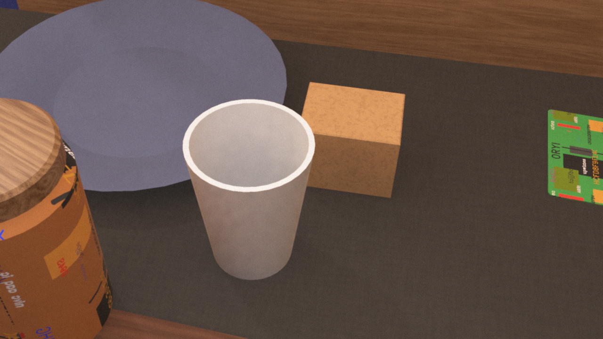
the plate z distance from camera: 0.518m
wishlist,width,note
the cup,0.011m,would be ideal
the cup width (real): 0.06m
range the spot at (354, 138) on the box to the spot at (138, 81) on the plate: 0.185m
